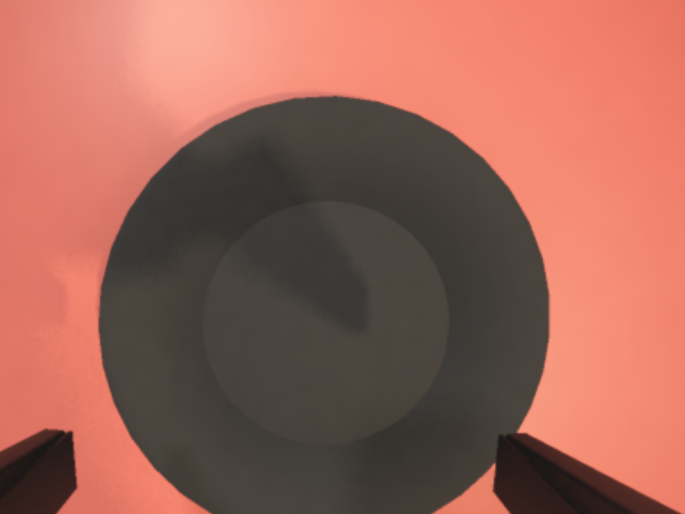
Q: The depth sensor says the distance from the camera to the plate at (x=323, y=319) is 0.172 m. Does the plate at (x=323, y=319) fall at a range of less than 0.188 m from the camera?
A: Yes.
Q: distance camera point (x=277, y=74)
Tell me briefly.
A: 0.169 m.
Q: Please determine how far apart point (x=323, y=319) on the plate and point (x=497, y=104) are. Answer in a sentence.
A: It comes to 0.079 m.
